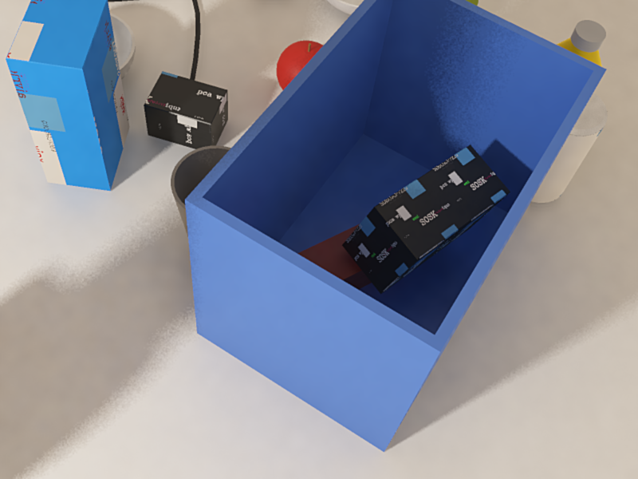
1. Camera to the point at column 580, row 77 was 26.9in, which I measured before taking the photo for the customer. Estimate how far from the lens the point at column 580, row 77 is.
26.9in
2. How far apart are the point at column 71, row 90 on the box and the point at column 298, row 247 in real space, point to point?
10.5in
